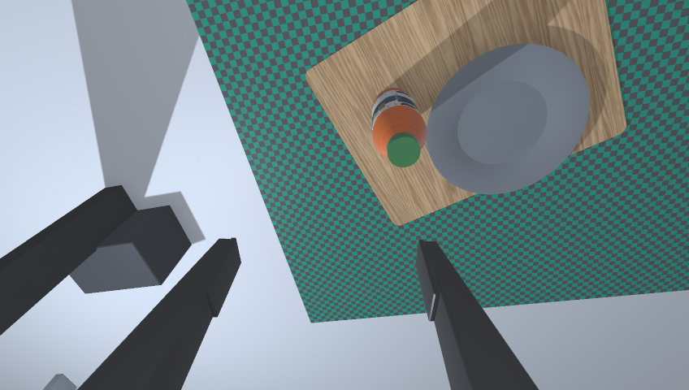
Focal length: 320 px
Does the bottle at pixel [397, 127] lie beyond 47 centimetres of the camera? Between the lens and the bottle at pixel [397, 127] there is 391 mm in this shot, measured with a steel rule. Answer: no
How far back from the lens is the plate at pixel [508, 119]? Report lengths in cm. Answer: The camera is 52.8 centimetres from the plate at pixel [508, 119].
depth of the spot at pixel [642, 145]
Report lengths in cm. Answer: The camera is 54.3 centimetres from the spot at pixel [642, 145].
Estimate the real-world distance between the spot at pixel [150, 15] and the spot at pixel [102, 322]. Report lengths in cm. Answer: It comes to 241.8 centimetres.
